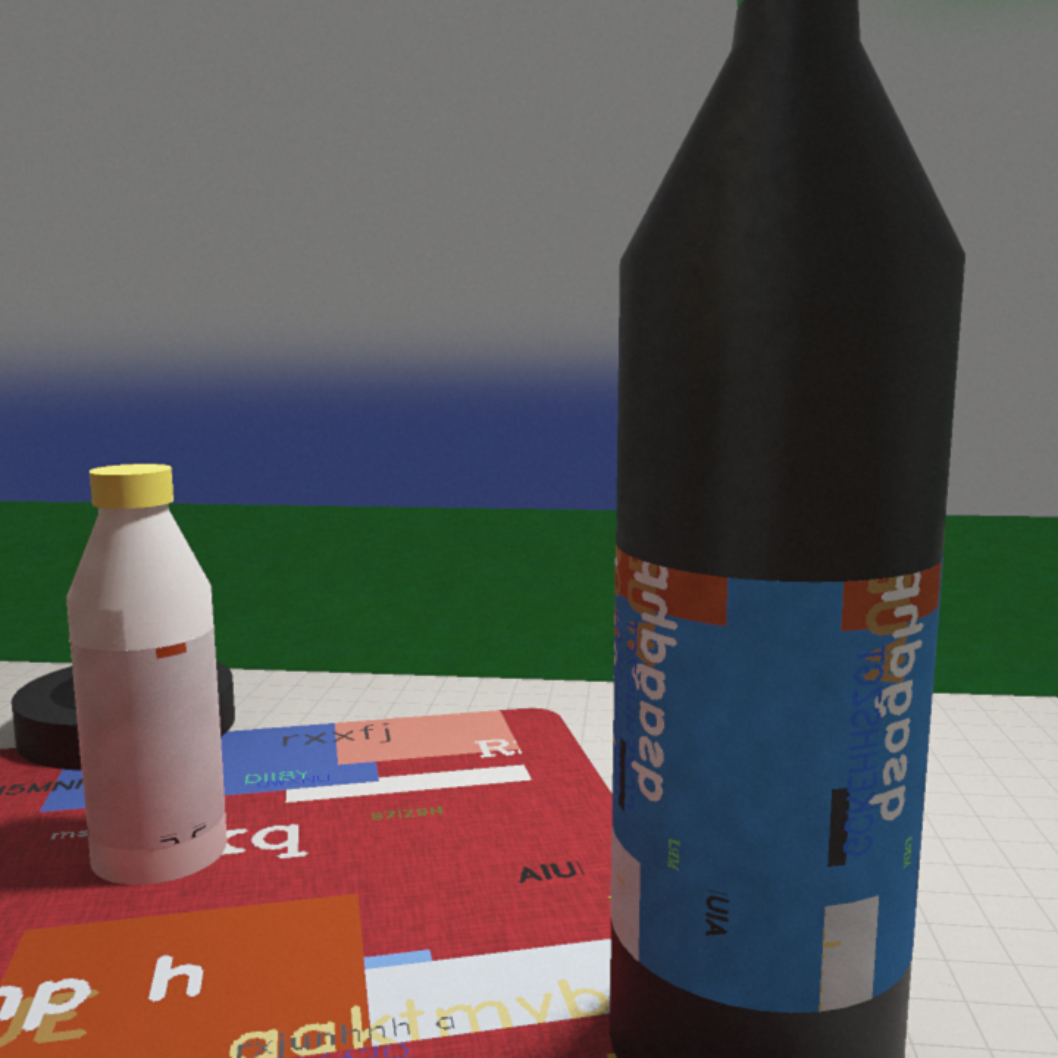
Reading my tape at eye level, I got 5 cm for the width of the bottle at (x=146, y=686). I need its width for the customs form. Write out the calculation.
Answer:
True span = 5.0 cm (your figure)
No estimate is needed, so the answer is 5.0 cm.
